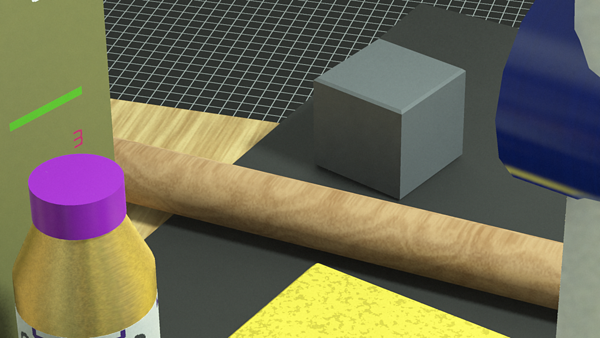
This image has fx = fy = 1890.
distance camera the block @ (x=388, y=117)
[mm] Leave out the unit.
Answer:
766
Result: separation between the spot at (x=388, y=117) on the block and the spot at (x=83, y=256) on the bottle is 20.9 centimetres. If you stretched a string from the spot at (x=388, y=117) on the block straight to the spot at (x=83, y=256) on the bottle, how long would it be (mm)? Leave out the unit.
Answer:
209
